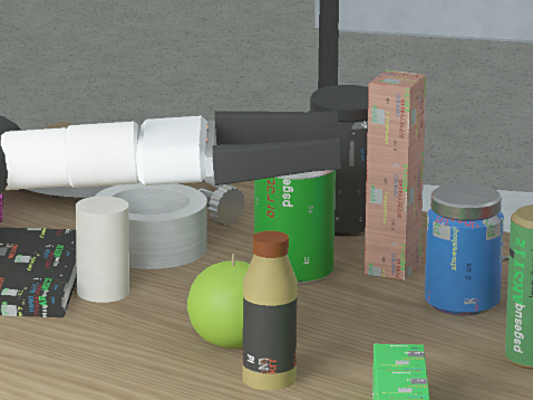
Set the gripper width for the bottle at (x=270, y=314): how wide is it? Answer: 0.04 meters.
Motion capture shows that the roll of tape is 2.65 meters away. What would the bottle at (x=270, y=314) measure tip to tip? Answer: 0.13 meters.
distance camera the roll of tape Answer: 2.65 meters.
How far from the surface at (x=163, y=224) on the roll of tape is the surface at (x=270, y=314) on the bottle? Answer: 0.3 meters.
